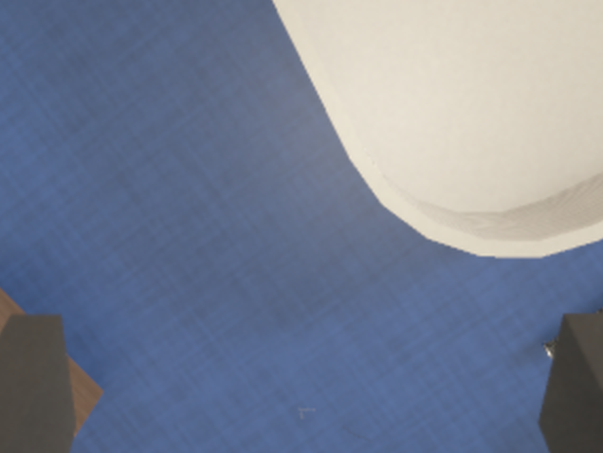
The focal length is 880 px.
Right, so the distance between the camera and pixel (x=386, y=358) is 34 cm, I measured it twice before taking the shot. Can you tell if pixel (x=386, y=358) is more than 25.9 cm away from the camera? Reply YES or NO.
YES
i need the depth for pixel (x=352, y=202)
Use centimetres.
~32.9 cm
